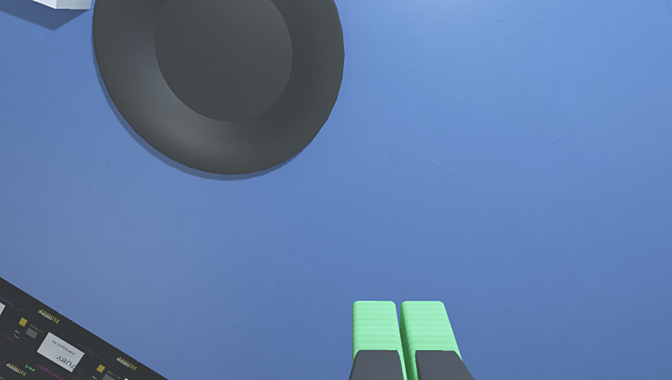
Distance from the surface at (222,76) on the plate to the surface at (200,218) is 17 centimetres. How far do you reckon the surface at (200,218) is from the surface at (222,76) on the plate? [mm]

170

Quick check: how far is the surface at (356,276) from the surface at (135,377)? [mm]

1696

